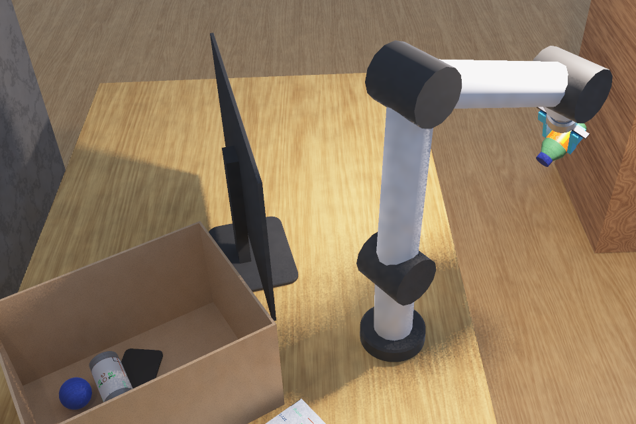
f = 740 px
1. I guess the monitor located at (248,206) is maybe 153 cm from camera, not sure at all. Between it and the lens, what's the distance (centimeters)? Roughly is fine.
Roughly 141 cm.
